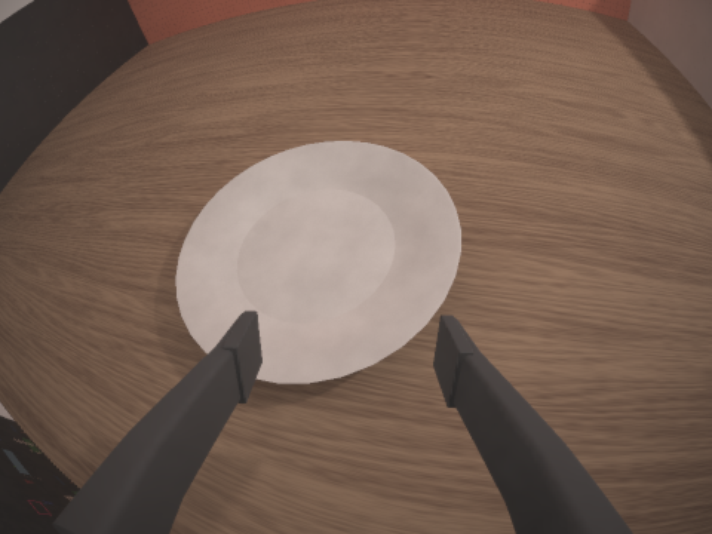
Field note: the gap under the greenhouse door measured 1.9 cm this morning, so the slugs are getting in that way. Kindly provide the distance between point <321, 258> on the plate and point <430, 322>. 10.4 cm
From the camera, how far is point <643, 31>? 53.3 cm
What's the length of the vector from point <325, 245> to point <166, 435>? 23 cm
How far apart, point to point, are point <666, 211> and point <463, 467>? 32.4 cm
